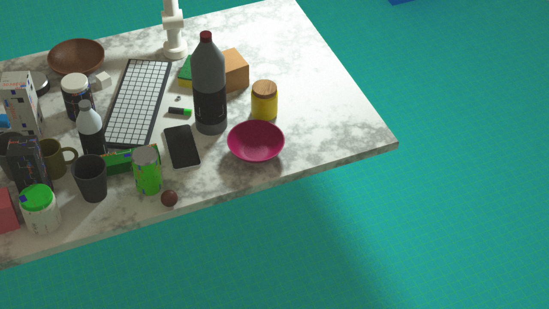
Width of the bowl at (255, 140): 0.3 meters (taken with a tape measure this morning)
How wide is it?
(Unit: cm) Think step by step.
Real size ≈ 30.0 cm, as given
So the width is 30.0 cm.
